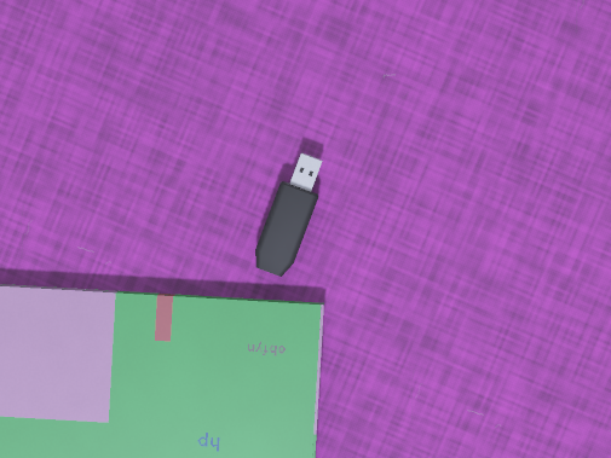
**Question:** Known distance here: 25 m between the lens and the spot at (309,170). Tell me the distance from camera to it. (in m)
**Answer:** I think there's been a mix-up: it looks like 1.43 m, not 25 m.

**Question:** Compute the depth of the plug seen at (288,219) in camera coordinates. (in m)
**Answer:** Roughly 1.43 m.

